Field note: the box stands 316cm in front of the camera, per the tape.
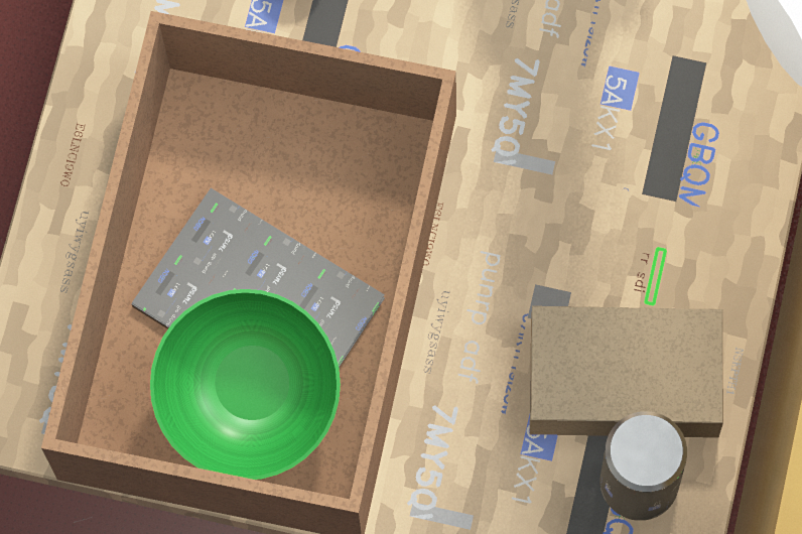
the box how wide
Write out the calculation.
Depth = 316.0 cm (from the question)
Edge pixels: (626, 416), (628, 308)
Apparent size = √((628 − 626)² + (416 − 308)²) = 108 px
Focal length ≈ 3550 px
Real size = depth × apparent size / focal length = 316.0 × 108 / 3550 = 9.6 cm
